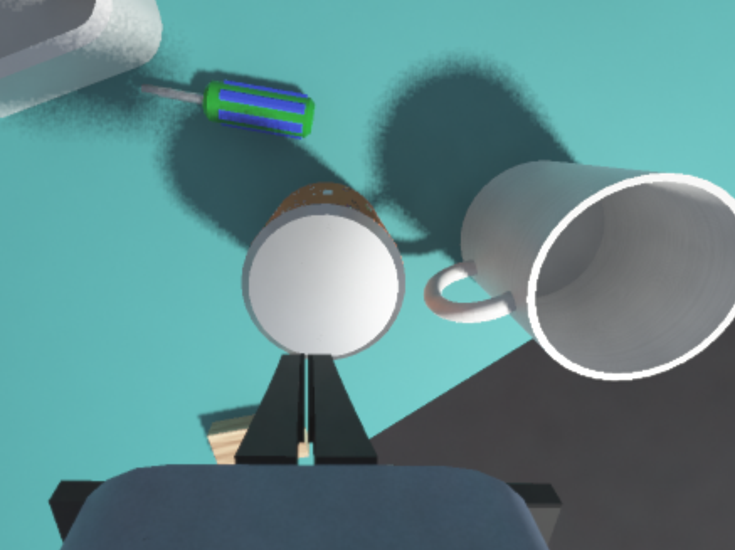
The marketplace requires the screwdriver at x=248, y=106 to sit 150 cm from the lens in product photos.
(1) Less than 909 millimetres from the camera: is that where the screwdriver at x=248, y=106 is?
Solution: yes
